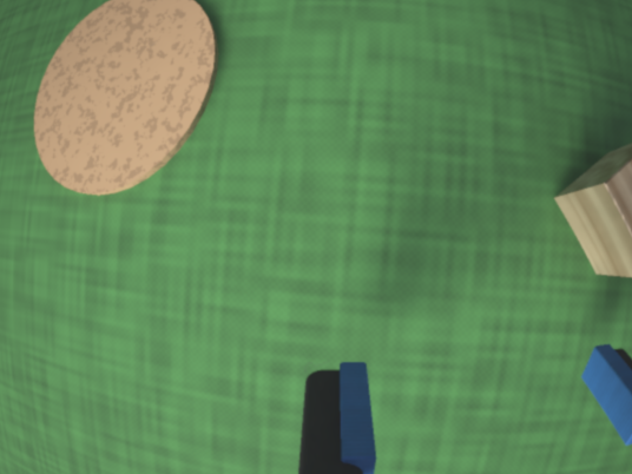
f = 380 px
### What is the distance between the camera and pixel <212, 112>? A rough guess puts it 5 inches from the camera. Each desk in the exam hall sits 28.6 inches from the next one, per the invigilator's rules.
About 5.1 inches

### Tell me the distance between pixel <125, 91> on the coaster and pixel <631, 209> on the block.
About 7 inches

